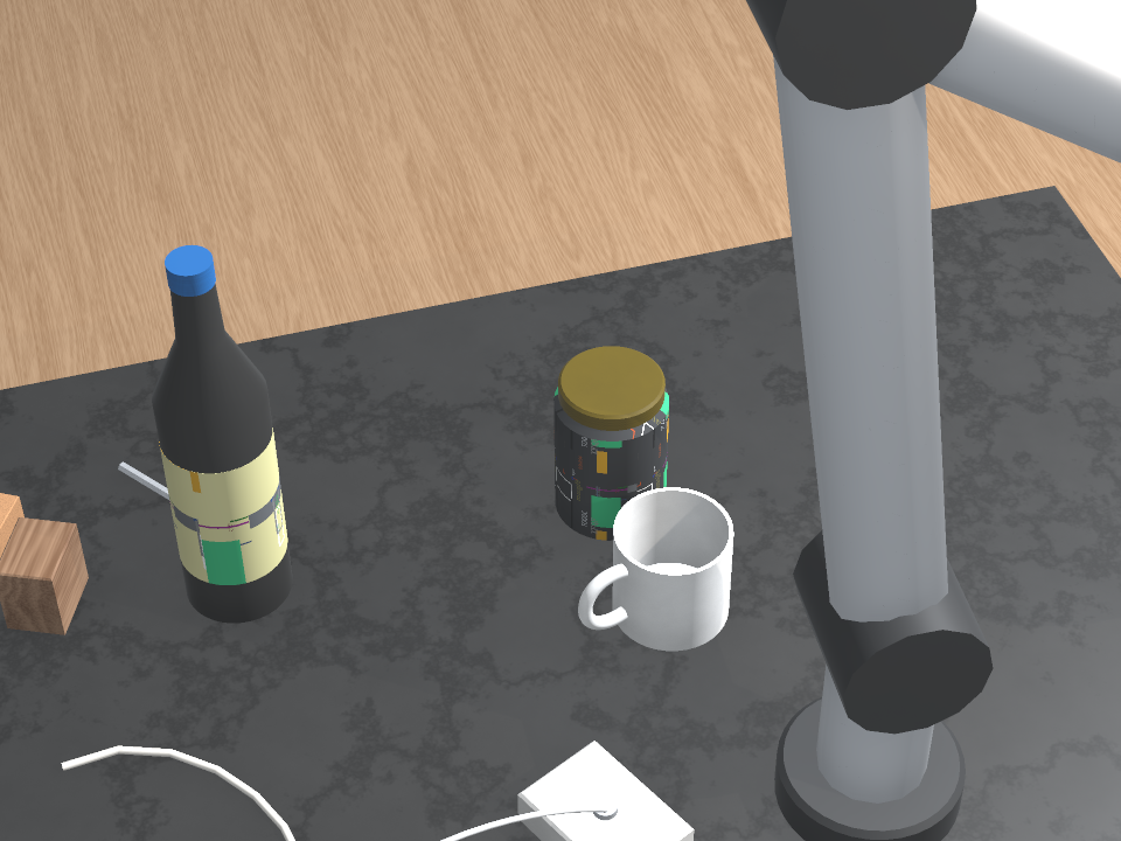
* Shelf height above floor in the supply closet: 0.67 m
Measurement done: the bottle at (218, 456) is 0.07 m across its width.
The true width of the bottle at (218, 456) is 0.07 m.
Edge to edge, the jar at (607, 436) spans 0.07 m.
